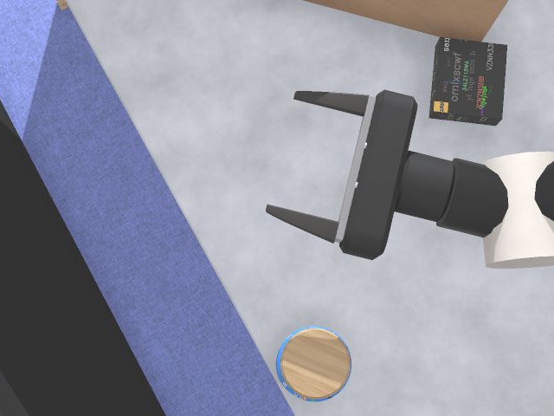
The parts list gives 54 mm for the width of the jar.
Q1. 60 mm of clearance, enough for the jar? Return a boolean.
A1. True

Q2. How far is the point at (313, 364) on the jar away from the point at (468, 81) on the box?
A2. 293 mm.

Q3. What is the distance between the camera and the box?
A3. 743 mm.

